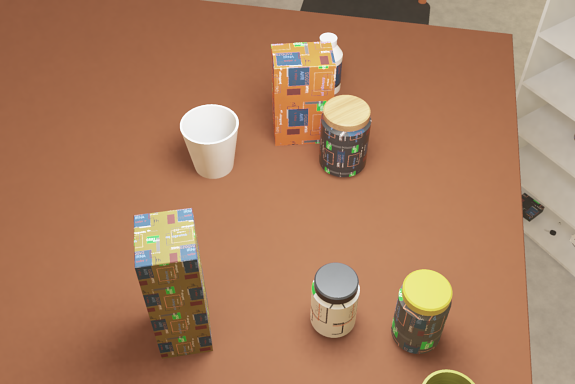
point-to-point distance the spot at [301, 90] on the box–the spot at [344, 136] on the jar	106 mm.
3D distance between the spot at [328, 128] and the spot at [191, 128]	223 mm.
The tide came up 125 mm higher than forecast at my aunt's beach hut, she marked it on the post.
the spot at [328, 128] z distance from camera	1002 mm.
